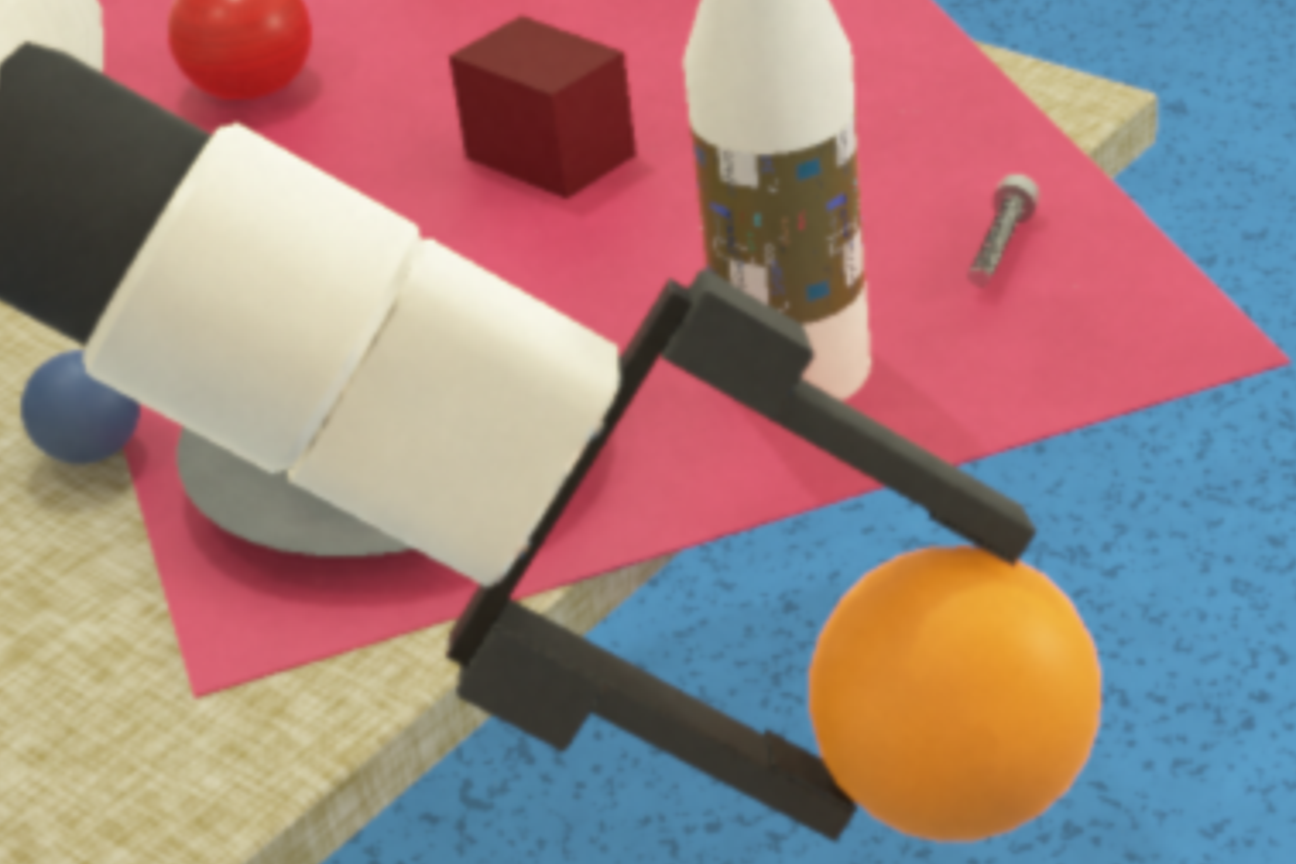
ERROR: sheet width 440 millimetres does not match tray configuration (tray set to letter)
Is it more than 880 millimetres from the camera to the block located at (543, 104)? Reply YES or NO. YES
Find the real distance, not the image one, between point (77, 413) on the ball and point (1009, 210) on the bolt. 375 millimetres
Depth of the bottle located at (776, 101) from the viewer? 859 millimetres
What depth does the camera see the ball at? 899 millimetres
